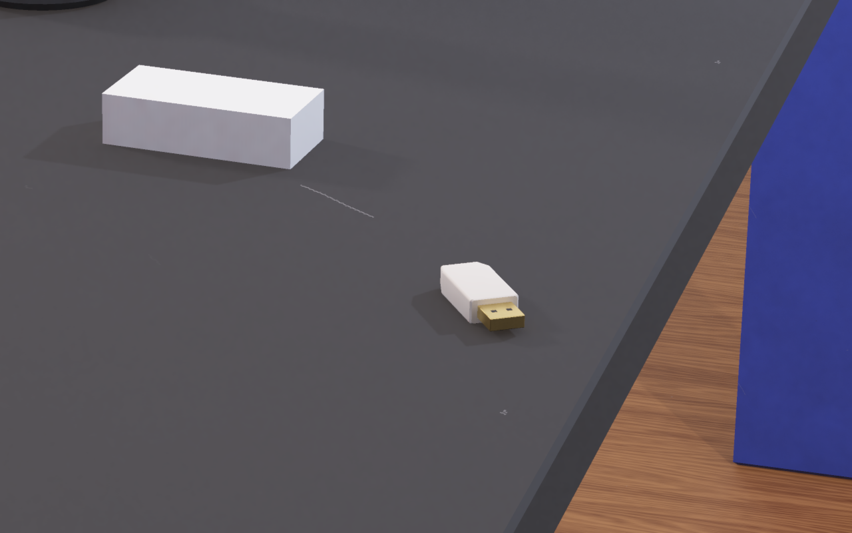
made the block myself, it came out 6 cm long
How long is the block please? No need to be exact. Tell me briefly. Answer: 6 cm end to end.
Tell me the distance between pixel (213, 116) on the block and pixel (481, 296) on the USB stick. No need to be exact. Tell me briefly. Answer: Straight line: 13 cm.
